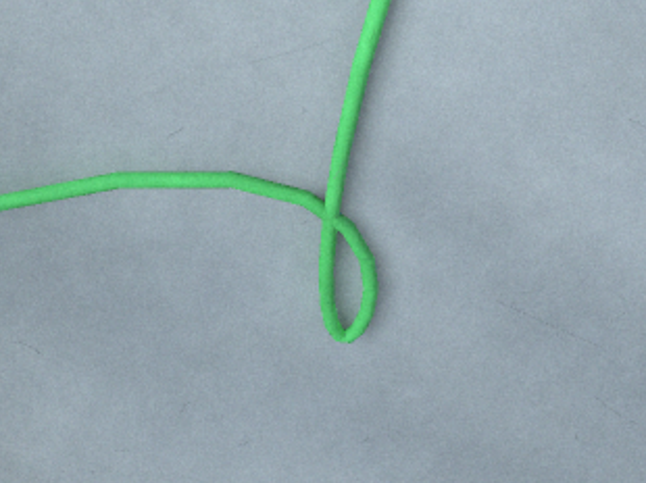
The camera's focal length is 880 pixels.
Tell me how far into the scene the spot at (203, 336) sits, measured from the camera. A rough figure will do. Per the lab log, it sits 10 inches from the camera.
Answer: You said it's 10 inches.
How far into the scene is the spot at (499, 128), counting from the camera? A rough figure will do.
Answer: The camera is 8 inches from the spot at (499, 128).
